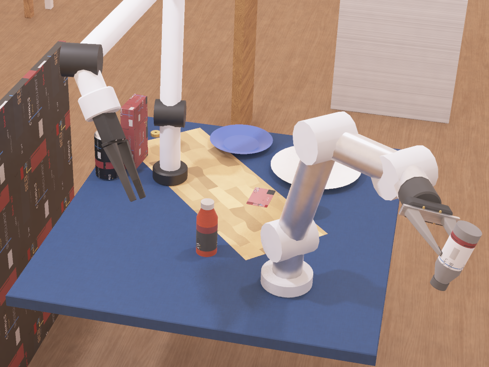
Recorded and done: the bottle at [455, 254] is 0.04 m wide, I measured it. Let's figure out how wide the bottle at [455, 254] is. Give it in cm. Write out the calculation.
Actual size ≈ 4.0 cm (given)
Answer: 4.0 cm
